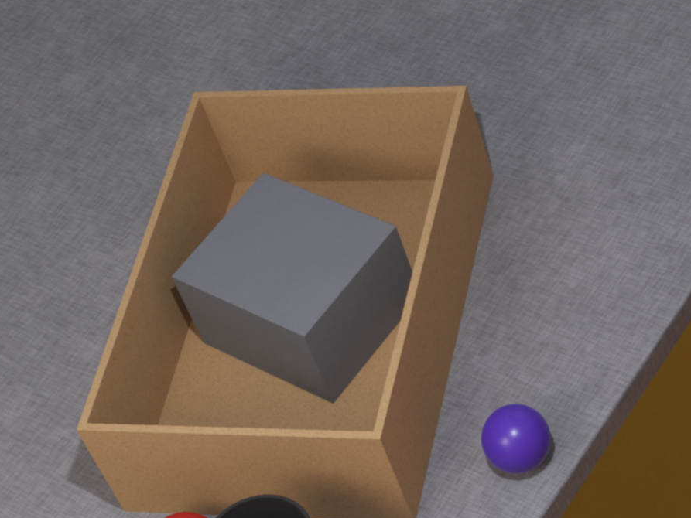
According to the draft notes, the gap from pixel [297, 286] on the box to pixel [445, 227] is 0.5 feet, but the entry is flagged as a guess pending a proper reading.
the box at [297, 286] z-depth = 6.1 feet
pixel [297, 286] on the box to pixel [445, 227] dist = 0.4 feet
